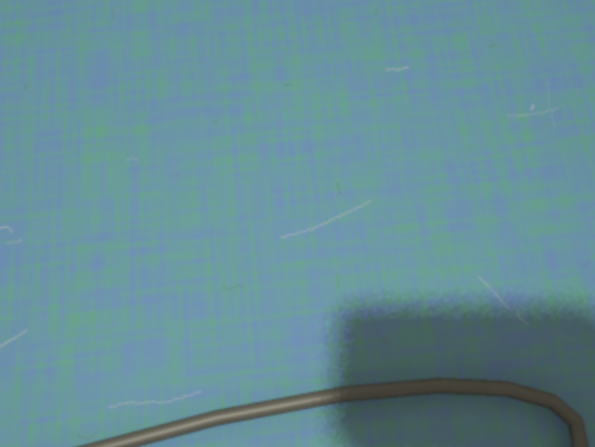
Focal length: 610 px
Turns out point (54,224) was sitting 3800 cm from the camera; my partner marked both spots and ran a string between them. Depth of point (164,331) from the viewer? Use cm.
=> 19.8 cm
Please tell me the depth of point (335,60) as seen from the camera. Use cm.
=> 23.5 cm
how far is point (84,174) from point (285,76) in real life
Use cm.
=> 8.2 cm
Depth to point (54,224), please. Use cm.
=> That 3800 cm doesn't fit this picture. I'd estimate 21.4 cm.
